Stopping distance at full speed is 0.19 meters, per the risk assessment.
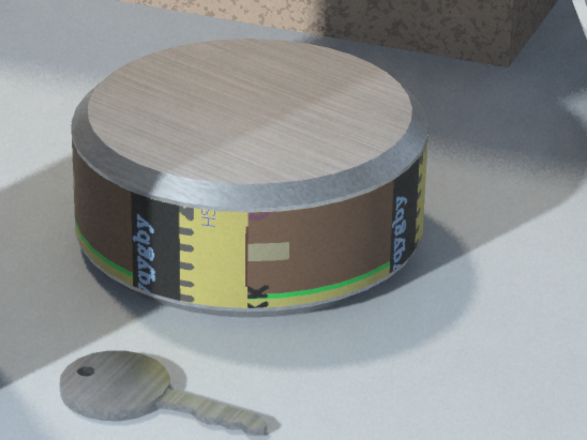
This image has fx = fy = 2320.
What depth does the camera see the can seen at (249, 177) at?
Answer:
0.522 meters.
